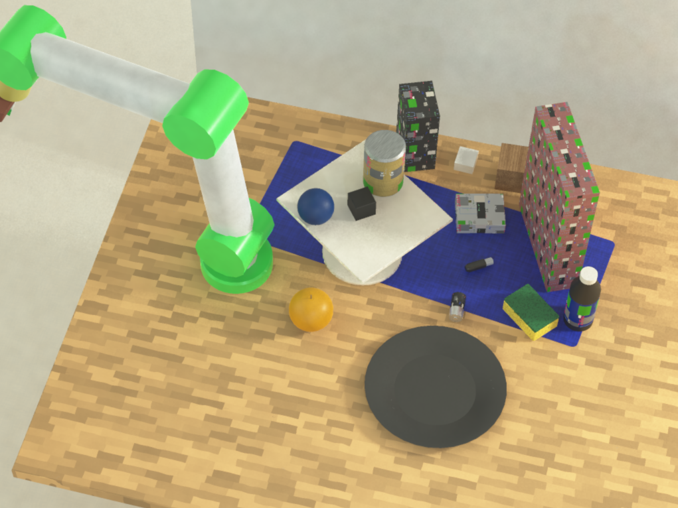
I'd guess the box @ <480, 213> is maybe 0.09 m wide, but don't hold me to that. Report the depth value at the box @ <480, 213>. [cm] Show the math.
Actual size ≈ 9.1 cm
Edges: (455, 213), (504, 213)
Apparent size = 504 − 455 = 49 px
Focal length ≈ 1700 px
Distance from the camera = focal length × actual size ÷ apparent size = 1700 × 9.1 ÷ 49 = 315.7 cm
